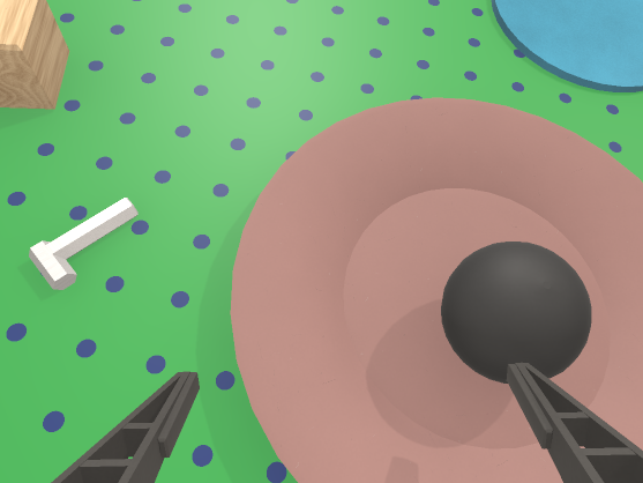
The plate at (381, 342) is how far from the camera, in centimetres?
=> about 16.5 cm
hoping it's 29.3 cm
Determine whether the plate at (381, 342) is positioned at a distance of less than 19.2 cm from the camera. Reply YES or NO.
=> YES
